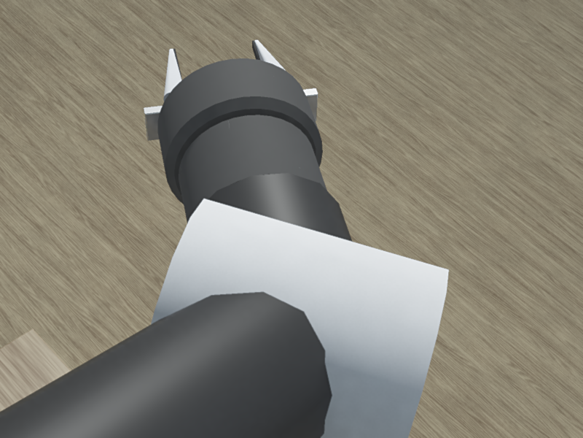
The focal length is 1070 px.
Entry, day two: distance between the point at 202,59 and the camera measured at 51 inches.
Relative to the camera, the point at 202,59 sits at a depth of 51 inches.
